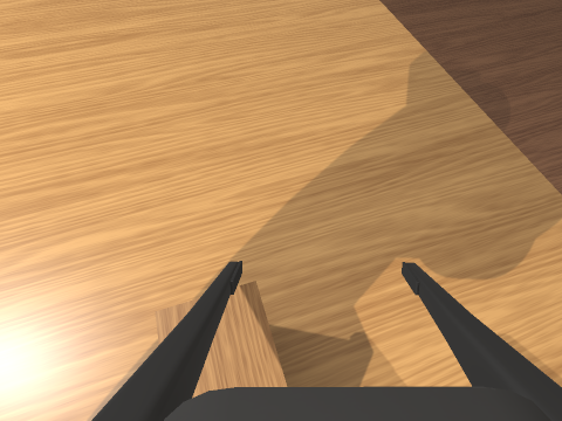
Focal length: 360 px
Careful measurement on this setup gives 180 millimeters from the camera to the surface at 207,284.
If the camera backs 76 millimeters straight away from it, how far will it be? 256 millimeters
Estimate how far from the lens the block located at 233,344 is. About 116 millimeters
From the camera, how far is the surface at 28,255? About 192 millimeters
